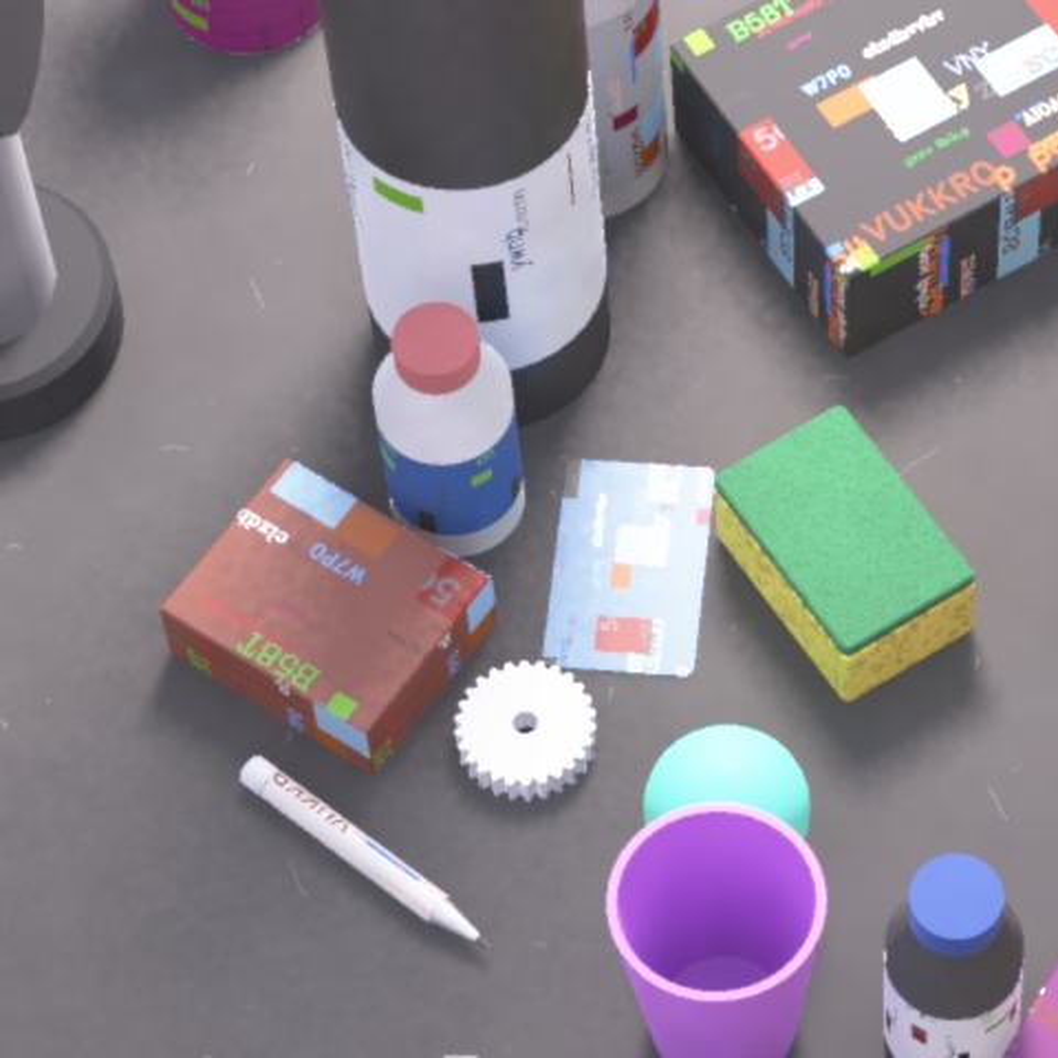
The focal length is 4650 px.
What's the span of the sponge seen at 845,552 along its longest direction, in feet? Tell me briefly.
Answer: I make the sponge seen at 845,552 about 0.3ft.
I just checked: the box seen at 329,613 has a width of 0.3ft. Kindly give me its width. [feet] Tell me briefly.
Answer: 0.3ft
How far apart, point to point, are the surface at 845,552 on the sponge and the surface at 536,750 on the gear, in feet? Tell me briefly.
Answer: It comes to 0.4ft.
